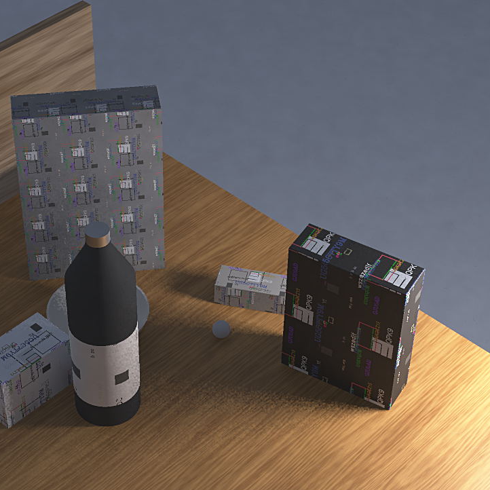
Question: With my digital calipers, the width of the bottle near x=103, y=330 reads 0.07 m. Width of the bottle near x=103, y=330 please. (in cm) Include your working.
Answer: True size = 7.0 cm (as stated)
No estimate is needed, so the answer is 7.0 cm.
